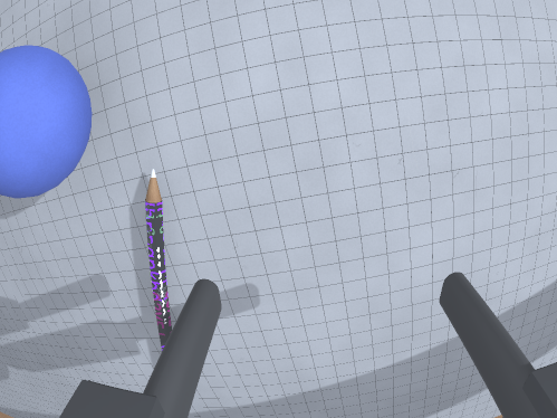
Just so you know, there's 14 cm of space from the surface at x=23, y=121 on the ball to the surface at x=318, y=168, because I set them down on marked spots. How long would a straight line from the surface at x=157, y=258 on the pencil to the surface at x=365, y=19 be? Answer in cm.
17 cm
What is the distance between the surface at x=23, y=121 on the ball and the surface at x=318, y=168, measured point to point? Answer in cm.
14 cm
